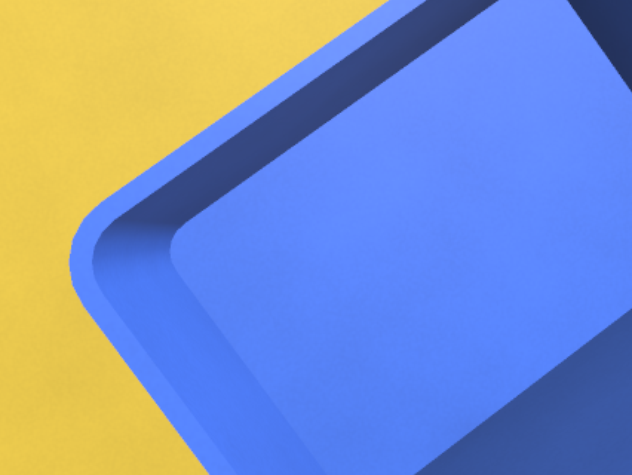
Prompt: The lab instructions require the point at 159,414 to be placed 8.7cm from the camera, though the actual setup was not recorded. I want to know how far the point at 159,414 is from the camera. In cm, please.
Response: 15.7

